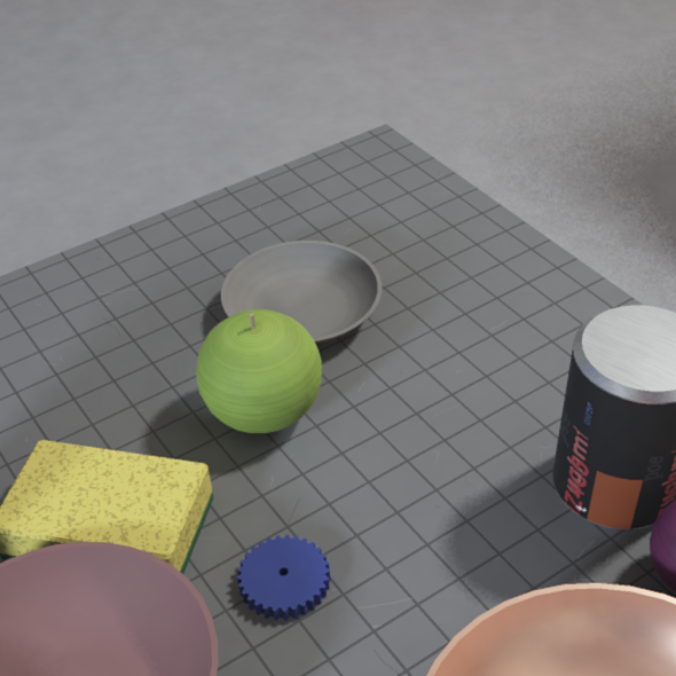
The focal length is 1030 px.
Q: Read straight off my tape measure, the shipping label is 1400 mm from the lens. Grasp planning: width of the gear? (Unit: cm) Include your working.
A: Distance from the camera ~ 56.1 cm
Edges: (237, 578), (329, 578)
Span in the image = 329 - 237 = 92 px
True span = distance from the camera * span in the image / focal length = 56.1 * 92 / 1030 = 5.0 cm
